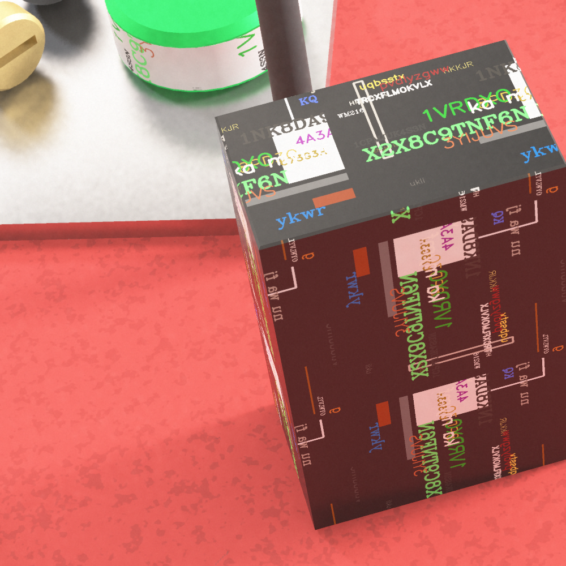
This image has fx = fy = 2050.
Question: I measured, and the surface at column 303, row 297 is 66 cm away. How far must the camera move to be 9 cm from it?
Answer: Going by the figure you gave, it's 57 cm.

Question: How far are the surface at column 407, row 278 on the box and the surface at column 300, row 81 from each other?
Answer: It comes to 14 cm.

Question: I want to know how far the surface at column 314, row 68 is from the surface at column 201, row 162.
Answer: 7.1 cm

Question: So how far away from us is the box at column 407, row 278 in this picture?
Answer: 66.6 cm.

